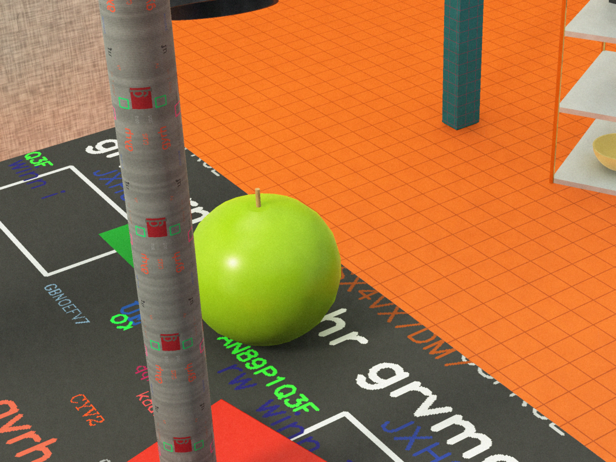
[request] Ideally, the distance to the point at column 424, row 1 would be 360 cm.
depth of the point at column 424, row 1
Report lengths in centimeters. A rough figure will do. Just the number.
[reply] 305
